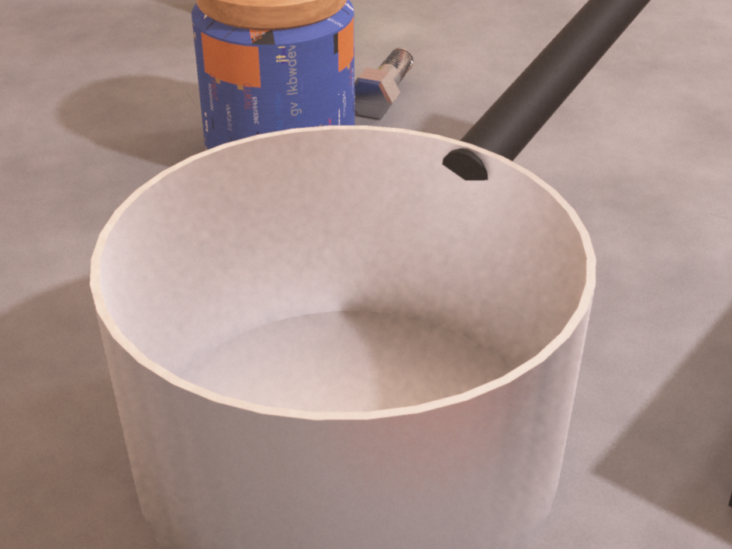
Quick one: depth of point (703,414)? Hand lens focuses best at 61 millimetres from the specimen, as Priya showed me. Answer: 442 millimetres.
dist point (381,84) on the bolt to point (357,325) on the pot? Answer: Just about 197 millimetres.
